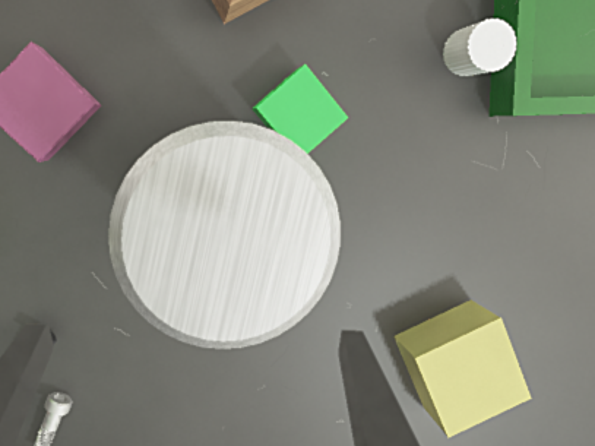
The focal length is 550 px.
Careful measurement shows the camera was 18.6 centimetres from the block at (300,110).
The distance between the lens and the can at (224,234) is 11.2 centimetres.
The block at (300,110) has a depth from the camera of 18.6 centimetres.
